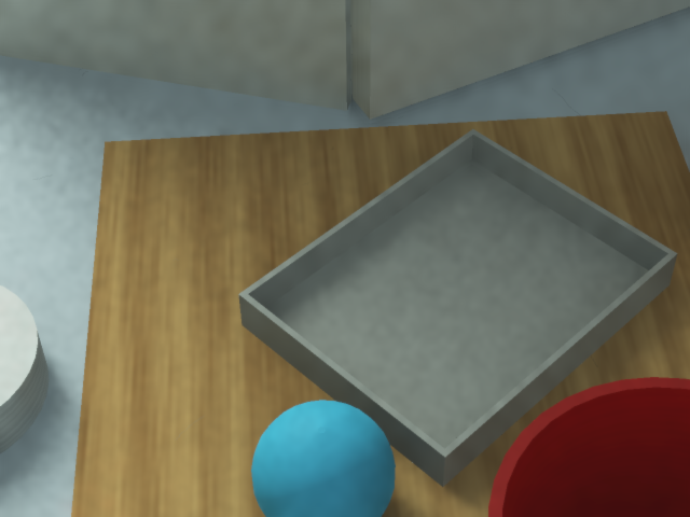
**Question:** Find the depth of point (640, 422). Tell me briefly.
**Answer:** Somewhere near 11.9 in.

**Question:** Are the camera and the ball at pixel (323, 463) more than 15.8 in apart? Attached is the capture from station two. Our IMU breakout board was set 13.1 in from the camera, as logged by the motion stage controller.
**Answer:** No.

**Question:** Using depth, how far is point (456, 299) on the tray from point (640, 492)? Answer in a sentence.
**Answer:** The distance is about 4.6 in.

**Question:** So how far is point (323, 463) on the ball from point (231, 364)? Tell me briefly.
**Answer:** ~3.2 in

